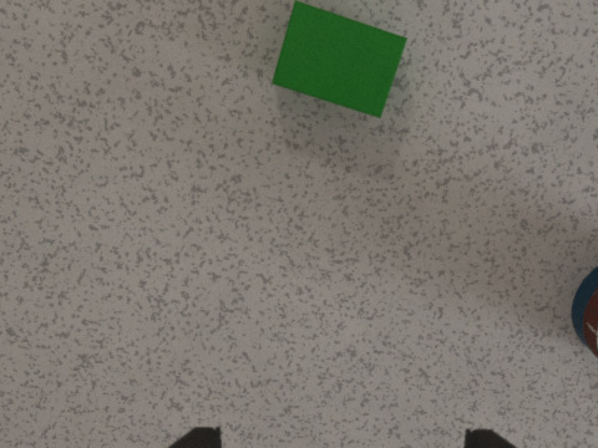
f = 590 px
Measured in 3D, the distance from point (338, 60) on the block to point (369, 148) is 0.056m.
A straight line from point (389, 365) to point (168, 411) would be 0.134m long.
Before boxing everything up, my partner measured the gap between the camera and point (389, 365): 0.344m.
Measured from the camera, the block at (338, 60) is 0.269m away.
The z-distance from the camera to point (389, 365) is 0.344m.
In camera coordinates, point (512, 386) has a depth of 0.348m.
